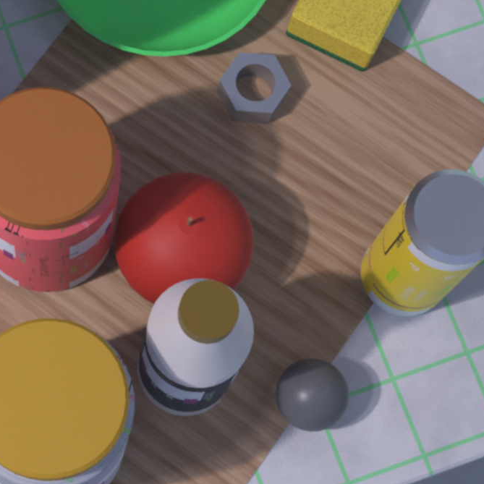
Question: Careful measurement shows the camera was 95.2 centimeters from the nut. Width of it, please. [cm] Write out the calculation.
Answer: Depth = 95.2 cm, as given
Opposite edges: (227, 70), (280, 106)
Size in the image = √((280 - 227)² + (106 - 70)²) = 64 px
Focal length ≈ 1540 px
Actual size = depth · size in the image / focal length = 95.2 · 64 / 1540 = 4.0 cm
